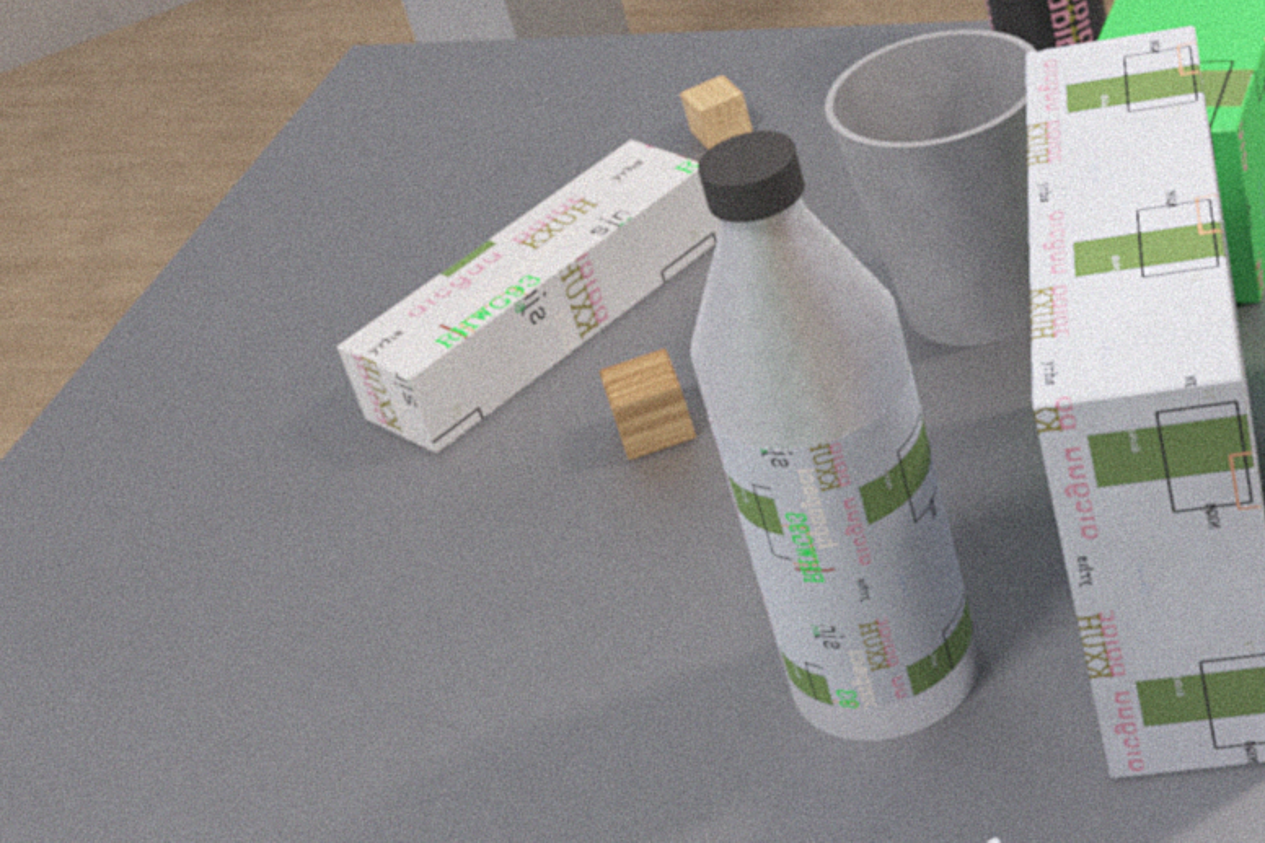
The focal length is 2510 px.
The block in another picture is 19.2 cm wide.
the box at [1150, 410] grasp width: 6 cm
